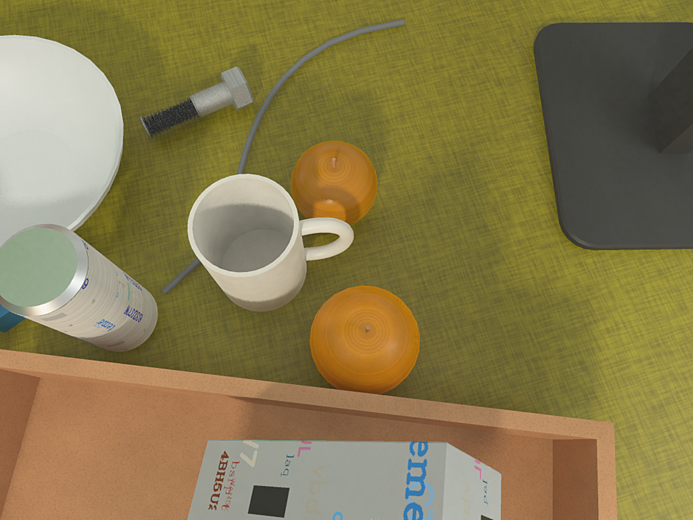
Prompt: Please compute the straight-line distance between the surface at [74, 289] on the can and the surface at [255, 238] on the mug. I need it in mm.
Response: Estimated: 167 millimeters.

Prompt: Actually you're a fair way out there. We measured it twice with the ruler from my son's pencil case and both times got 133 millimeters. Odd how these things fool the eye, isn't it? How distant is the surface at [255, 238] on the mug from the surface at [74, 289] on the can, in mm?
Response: You said it's 133 millimeters.

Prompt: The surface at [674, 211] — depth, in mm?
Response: That's 360 millimeters.

